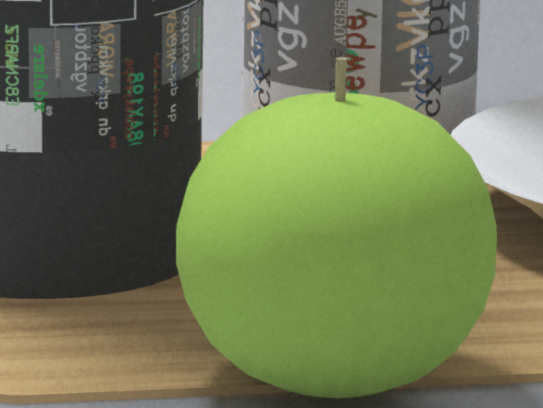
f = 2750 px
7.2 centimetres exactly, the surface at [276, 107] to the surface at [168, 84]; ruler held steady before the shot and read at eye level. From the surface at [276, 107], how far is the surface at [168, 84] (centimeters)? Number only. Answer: 7.2
